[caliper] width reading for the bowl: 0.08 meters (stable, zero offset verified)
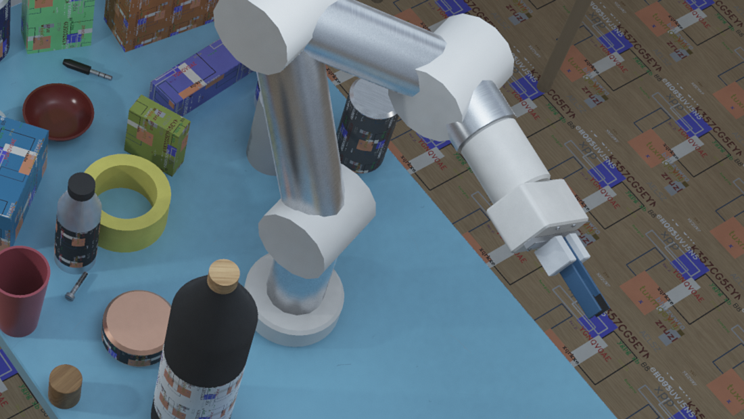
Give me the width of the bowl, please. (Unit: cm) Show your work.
Actual size = 8.0 cm (as stated)
There's nothing to calculate: the width is 8.0 cm.
